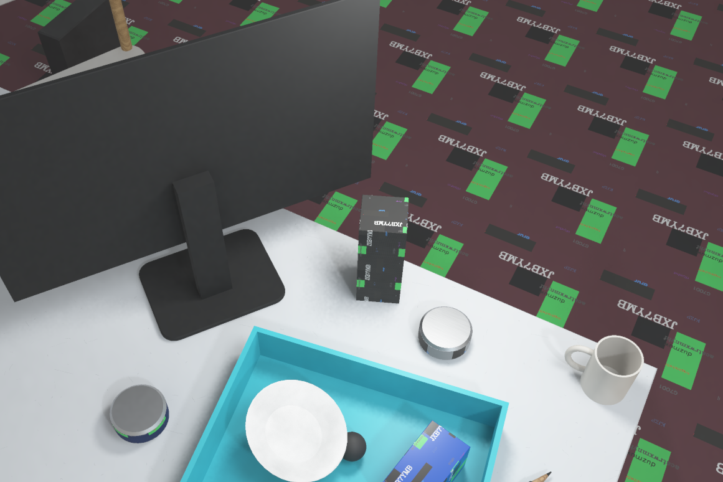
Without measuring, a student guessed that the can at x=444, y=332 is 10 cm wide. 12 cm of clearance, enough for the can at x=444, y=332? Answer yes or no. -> yes
